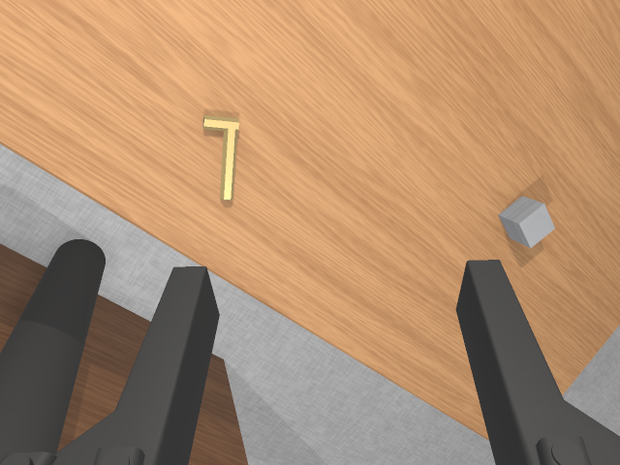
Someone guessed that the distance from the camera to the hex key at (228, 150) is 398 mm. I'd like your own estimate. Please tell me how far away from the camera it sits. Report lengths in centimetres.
29.9 cm
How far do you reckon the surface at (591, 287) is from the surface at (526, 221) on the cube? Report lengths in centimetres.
13.5 cm
